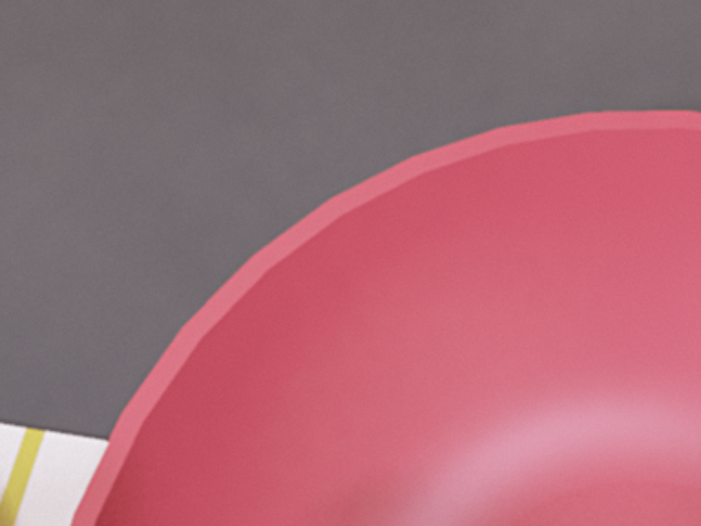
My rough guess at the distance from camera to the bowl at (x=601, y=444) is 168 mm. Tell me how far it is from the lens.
178 mm.

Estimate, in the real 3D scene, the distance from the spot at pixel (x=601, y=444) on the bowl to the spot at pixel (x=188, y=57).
110 mm.

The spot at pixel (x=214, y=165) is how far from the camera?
214 mm.

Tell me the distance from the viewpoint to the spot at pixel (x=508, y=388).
178 mm.

